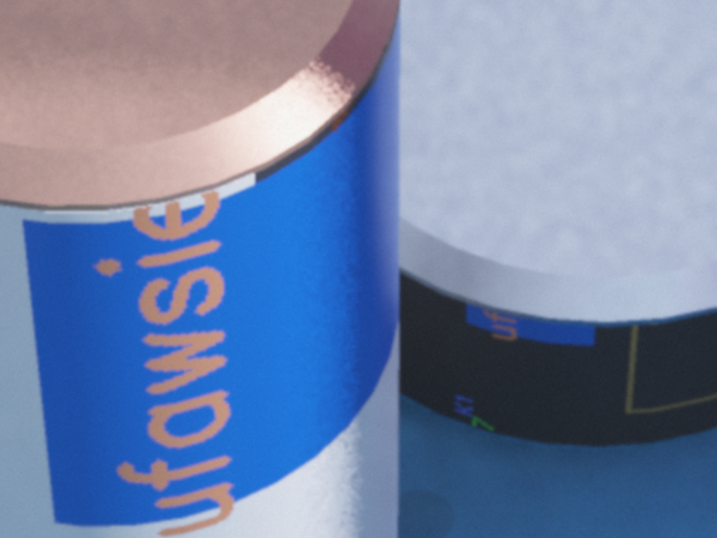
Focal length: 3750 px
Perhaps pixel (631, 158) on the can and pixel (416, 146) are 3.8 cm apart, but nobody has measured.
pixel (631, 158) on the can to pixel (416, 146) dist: 2.9 cm
